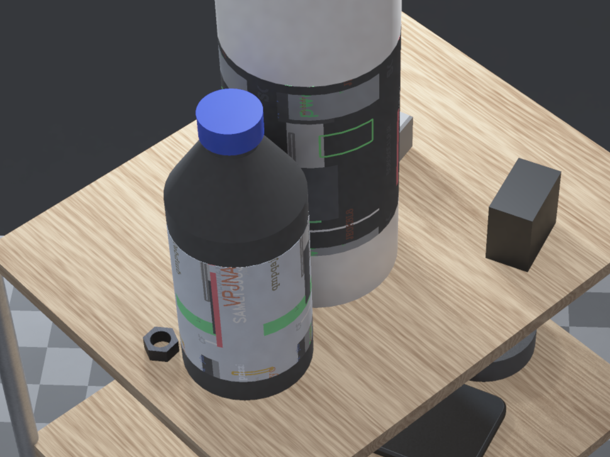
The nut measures 1.7 centimetres across.
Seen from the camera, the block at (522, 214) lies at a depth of 95.5 centimetres.
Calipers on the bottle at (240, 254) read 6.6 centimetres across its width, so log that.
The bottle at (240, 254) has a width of 6.6 centimetres.
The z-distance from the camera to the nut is 94.6 centimetres.
